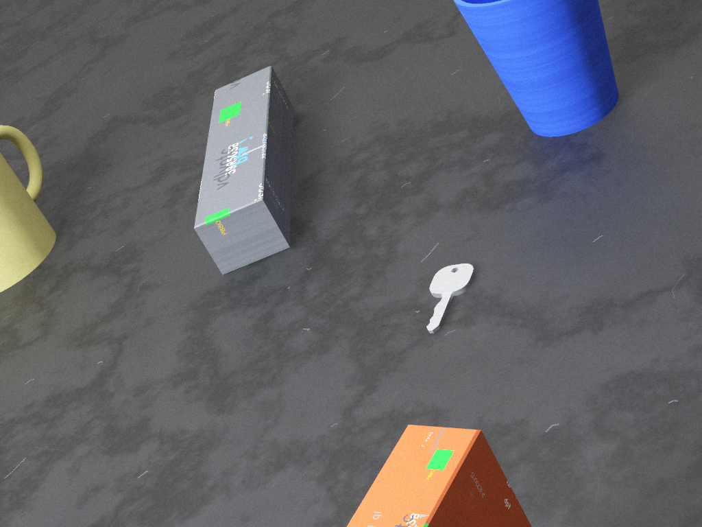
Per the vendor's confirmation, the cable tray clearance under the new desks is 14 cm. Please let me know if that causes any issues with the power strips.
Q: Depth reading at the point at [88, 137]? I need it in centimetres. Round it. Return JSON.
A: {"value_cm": 102}
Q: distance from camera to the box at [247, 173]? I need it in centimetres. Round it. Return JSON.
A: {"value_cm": 75}
